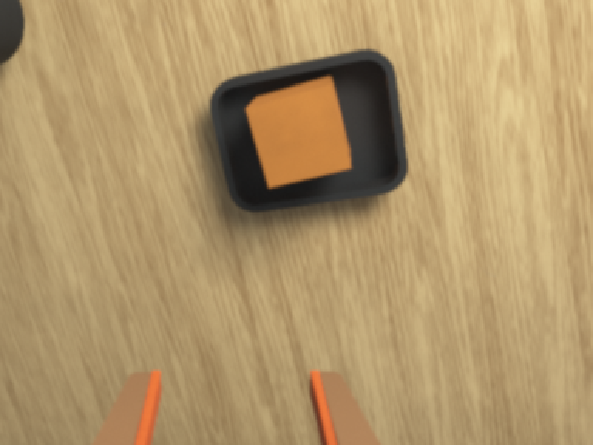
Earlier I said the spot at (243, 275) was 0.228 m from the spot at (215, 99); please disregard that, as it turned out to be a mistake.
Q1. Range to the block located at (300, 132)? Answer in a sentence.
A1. I'd estimate 0.332 m.

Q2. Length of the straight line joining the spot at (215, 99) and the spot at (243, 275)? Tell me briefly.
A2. Estimated: 0.143 m.

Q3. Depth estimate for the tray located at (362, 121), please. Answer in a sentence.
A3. That's 0.379 m.

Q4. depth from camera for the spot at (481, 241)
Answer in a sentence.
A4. The camera is 0.407 m from the spot at (481, 241).

